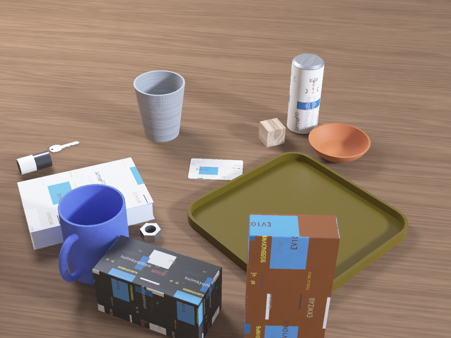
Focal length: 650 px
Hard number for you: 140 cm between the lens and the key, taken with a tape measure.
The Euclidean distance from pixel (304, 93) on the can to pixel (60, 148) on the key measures 53.6 cm.
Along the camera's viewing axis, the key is 140 cm out.
